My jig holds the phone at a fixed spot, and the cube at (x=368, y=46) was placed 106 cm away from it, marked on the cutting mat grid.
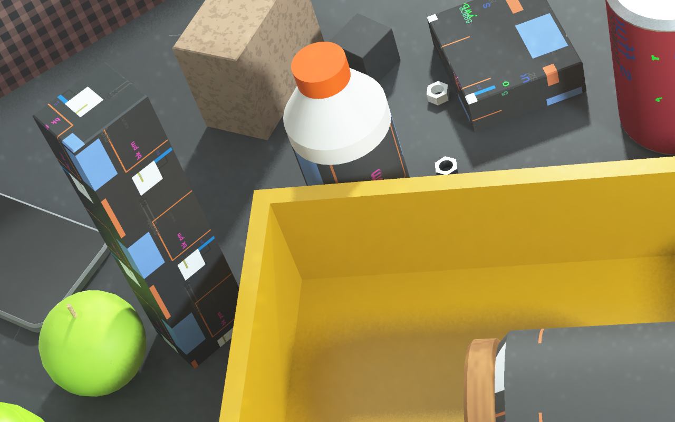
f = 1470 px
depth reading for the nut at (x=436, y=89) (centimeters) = 106
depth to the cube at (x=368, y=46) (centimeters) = 106
